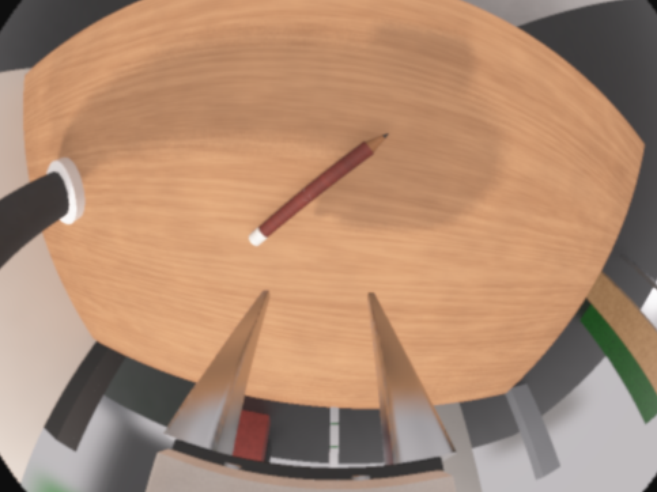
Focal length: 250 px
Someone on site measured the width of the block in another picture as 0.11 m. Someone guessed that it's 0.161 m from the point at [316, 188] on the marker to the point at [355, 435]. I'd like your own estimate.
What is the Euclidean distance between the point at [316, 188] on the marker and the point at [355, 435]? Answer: 2.77 m
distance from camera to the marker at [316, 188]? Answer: 0.184 m
